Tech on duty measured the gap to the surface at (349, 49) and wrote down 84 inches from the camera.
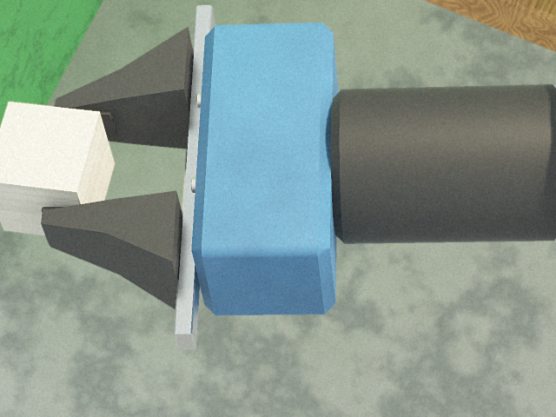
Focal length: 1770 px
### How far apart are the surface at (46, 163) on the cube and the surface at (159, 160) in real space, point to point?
About 53 inches

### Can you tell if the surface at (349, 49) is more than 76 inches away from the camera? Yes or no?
Yes

